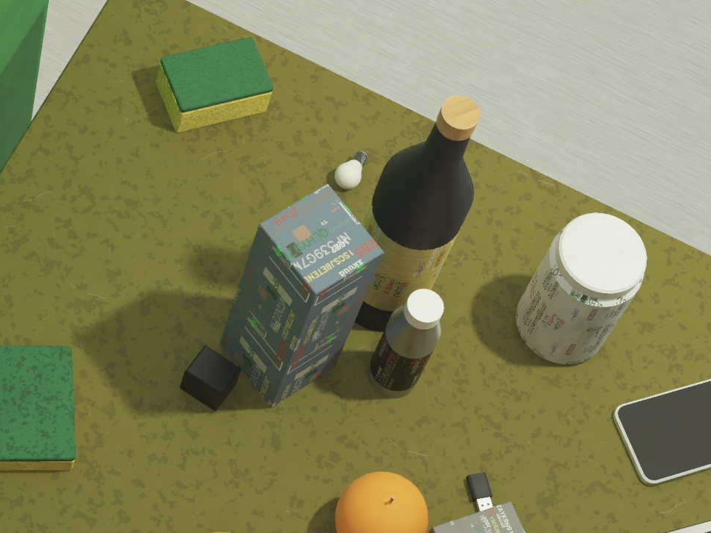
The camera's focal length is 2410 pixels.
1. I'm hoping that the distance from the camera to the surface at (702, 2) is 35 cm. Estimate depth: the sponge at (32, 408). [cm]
The camera is 194 cm from the sponge at (32, 408).
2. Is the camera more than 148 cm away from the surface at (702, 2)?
yes
